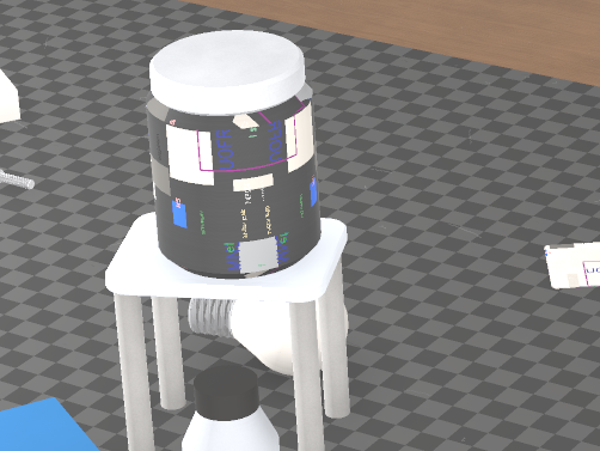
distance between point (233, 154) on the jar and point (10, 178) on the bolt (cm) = 43
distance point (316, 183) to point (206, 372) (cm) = 13
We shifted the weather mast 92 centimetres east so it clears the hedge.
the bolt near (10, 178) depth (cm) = 184
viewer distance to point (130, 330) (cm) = 149
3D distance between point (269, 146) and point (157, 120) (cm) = 6
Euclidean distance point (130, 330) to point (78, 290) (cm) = 23
